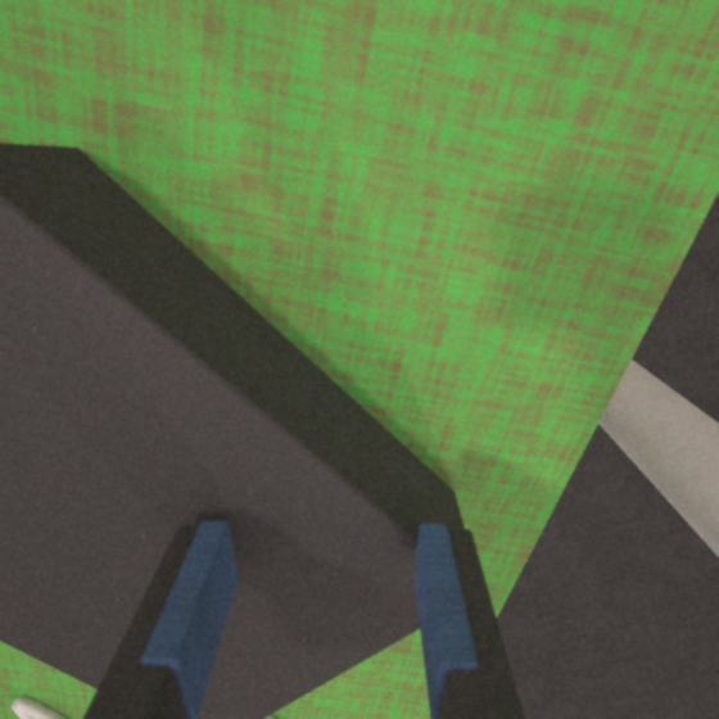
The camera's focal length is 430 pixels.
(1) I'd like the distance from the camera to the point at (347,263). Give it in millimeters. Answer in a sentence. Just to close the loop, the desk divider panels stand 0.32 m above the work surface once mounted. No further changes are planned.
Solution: Its depth is about 144 millimetres.
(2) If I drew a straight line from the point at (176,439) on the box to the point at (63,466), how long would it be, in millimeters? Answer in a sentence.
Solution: It comes to 34 millimetres.
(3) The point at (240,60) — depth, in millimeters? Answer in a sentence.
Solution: I'd say 121 millimetres.
